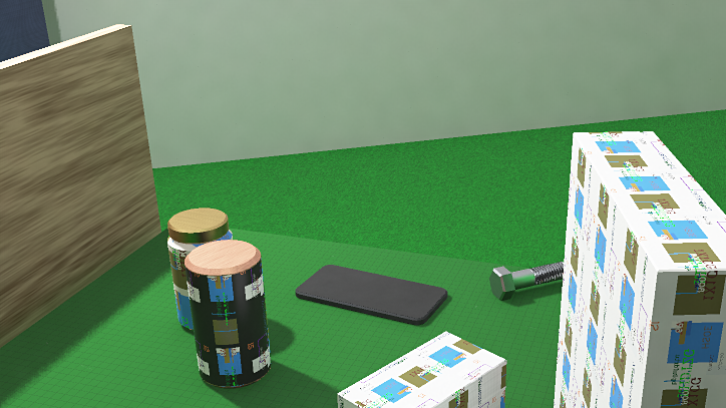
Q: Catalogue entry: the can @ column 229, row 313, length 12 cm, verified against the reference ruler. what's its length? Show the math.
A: True size = 12.0 cm (your figure)
There's nothing to calculate: the length is 12.0 cm.
